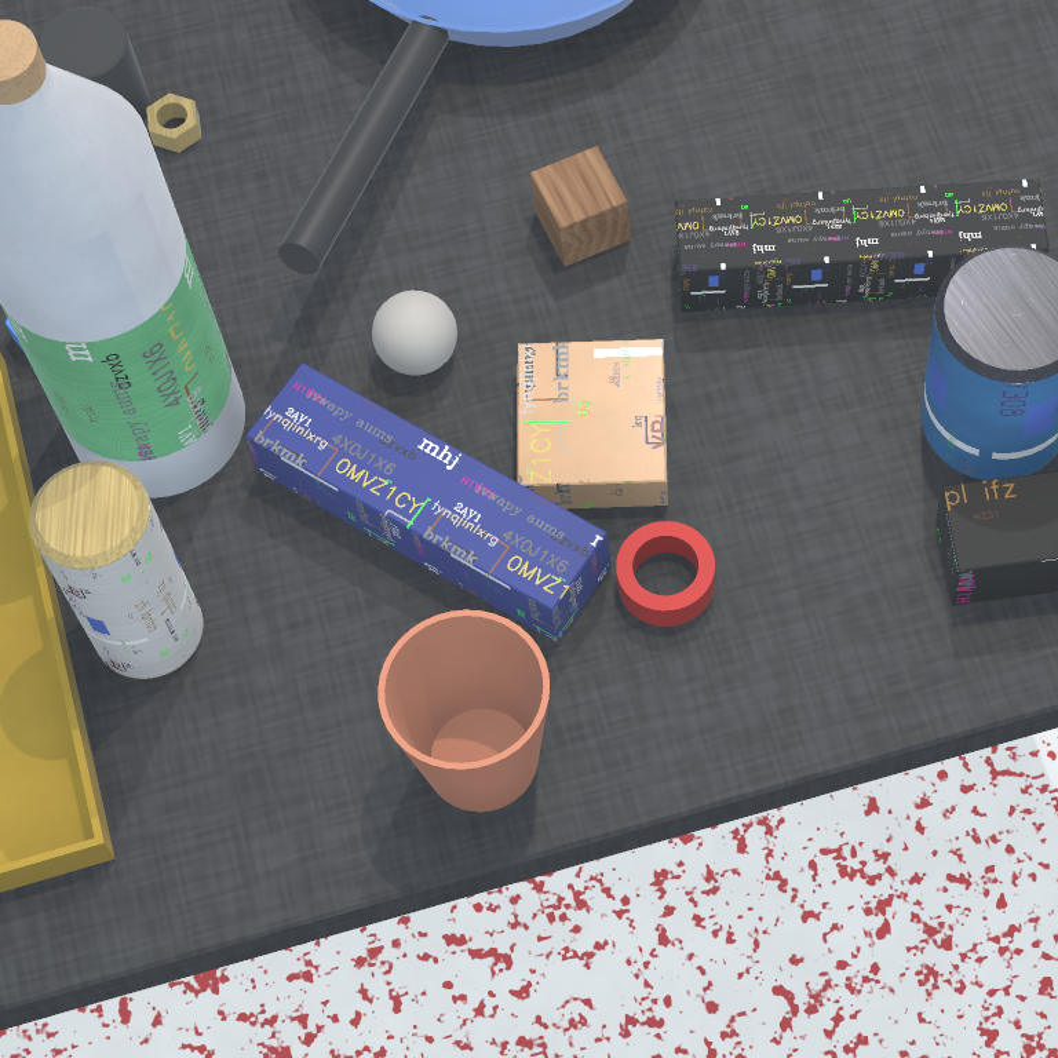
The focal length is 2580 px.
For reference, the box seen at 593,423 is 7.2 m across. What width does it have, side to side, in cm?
About 7.2cm, going by the photo. Is 7.2 m a typo?
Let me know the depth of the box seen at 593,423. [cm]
127cm
